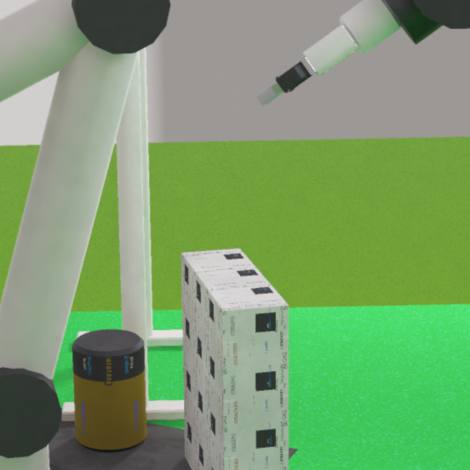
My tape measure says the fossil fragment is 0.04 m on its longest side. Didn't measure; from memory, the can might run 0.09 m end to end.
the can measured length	0.12 m.
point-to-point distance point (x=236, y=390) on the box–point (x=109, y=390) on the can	0.23 m.
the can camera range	1.51 m.
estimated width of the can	0.07 m.
